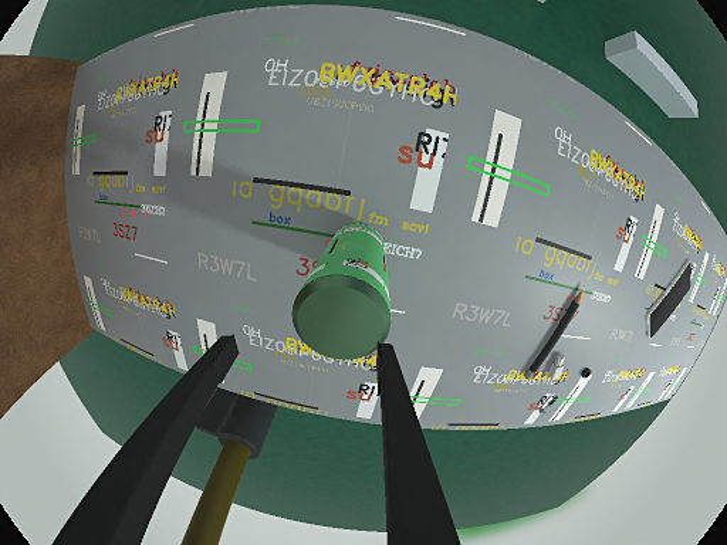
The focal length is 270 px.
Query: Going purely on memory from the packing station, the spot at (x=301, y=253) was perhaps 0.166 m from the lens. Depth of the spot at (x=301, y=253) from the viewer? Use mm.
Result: About 264 mm.
